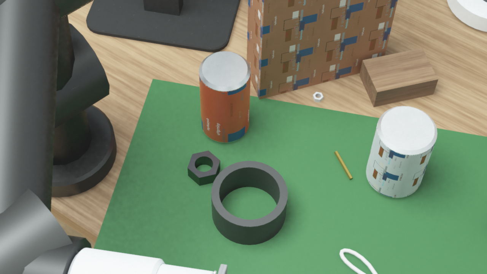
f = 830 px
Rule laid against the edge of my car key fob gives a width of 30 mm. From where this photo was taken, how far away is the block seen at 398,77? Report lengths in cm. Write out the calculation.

True size: about 6.9 cm
Opposite edges: (393, 53), (403, 100)
Size in the image = sqrt((403 - 393)^2 + (100 - 53)^2) = 48 px
Distance from the camera = focal length * true size / size in the image = 830 * 6.9 / 48 = 119.3 cm
